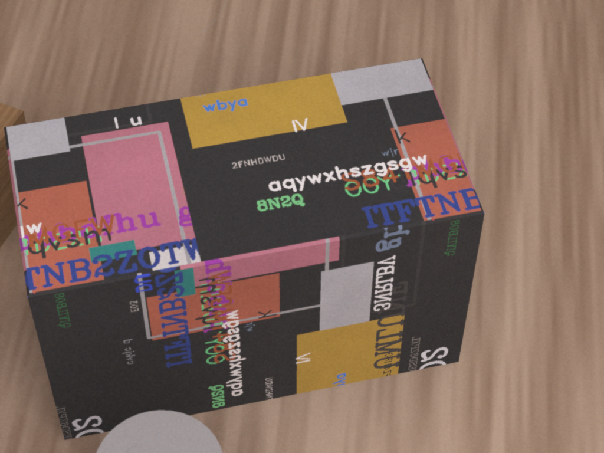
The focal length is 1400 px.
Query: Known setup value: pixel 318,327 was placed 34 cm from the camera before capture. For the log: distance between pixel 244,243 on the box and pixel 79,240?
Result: roughly 3.7 cm
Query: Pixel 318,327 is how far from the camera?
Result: 34 cm
